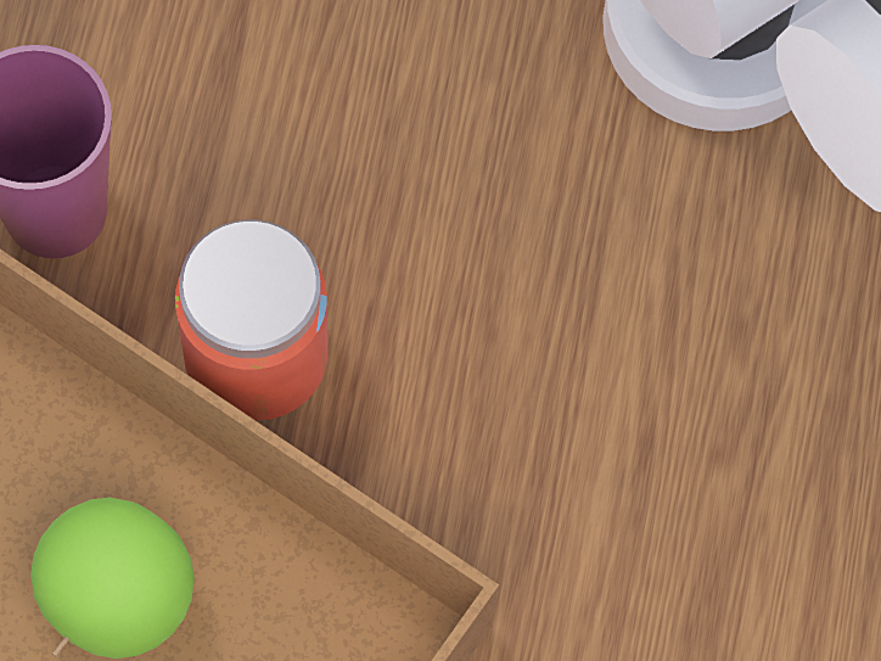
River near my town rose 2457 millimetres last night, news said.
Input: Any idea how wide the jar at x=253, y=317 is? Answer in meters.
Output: 0.07
